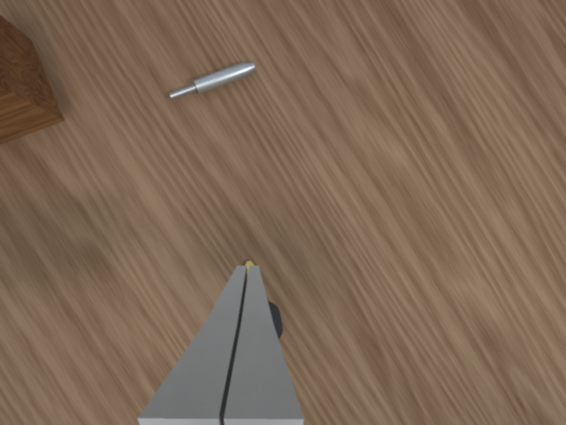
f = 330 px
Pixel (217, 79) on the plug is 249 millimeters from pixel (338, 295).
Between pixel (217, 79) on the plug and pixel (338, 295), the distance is 249 millimeters.
